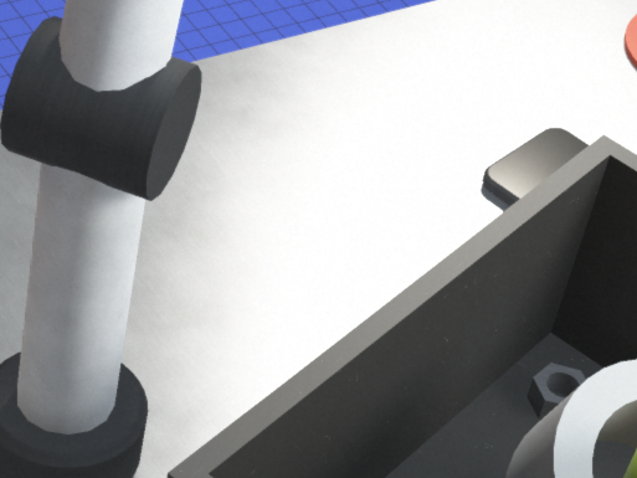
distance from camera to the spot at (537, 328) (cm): 98.9
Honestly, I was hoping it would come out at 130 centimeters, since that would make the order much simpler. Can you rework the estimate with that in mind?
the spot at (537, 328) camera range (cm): 98.9
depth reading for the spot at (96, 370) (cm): 85
